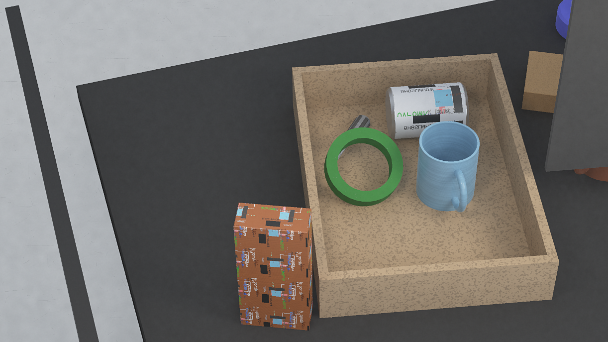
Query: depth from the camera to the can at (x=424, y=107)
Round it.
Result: 6 feet
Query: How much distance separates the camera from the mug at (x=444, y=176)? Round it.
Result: 6 feet
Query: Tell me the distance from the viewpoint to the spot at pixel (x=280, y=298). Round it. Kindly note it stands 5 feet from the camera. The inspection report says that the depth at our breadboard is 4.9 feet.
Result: 5 feet
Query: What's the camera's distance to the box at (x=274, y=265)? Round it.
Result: 5 feet
